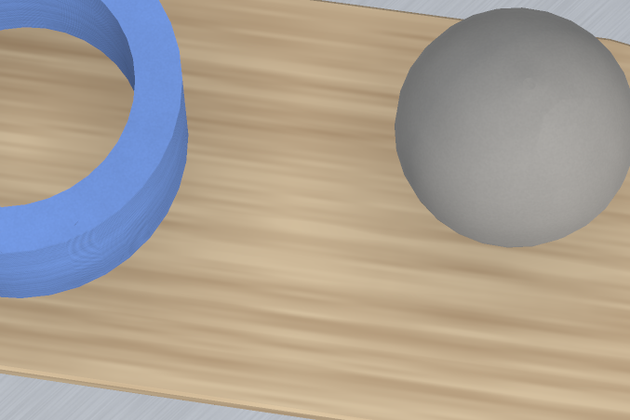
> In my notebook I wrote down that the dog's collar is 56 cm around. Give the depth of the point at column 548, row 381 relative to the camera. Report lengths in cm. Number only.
61.9
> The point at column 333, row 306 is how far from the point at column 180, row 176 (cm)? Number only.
6.2
